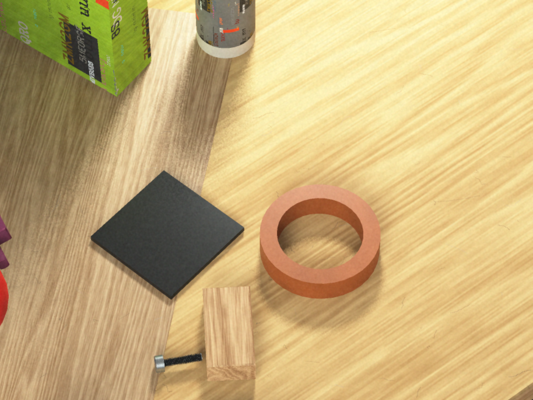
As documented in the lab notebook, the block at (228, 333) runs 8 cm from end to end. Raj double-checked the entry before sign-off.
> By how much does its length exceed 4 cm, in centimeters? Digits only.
4
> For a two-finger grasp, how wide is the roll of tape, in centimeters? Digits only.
10
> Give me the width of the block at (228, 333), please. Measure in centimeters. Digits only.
4
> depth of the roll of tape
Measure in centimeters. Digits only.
175
